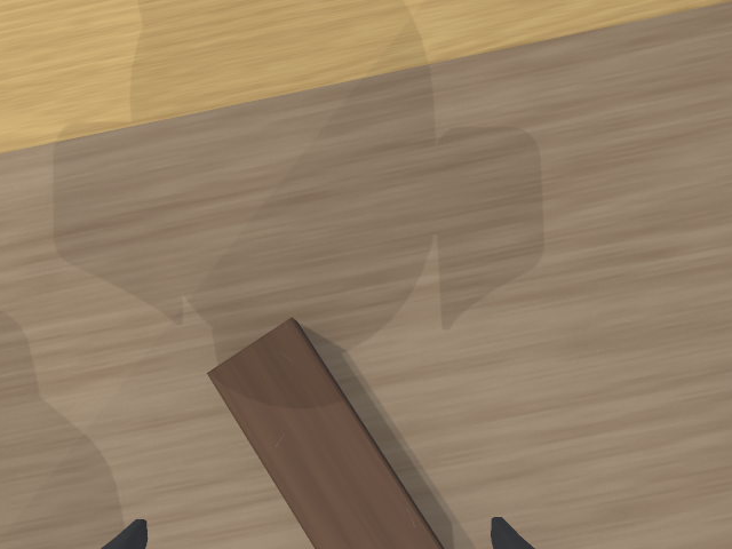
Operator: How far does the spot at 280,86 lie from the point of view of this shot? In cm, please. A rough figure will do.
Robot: 26
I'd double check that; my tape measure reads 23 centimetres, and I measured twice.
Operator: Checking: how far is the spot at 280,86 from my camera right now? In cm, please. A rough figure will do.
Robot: 23
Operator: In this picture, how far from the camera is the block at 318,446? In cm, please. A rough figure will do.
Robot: 20
